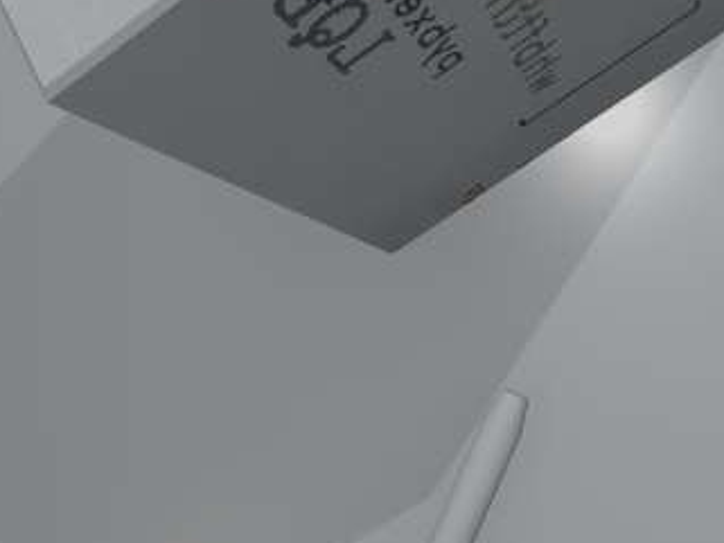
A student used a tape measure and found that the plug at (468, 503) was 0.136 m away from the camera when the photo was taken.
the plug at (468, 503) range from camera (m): 0.136
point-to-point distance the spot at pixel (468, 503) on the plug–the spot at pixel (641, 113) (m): 0.077
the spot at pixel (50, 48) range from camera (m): 0.077
